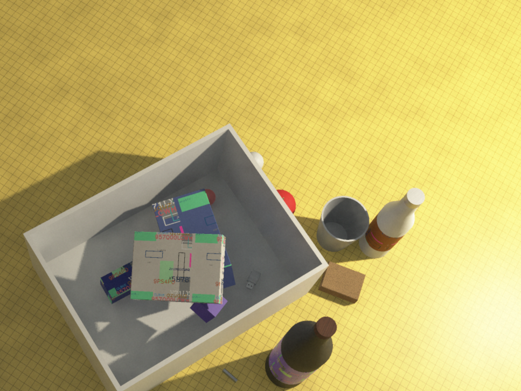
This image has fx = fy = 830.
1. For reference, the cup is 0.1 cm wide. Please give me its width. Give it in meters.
I think there's been a mix-up: it looks like 0.1 m, not 0.1 cm.
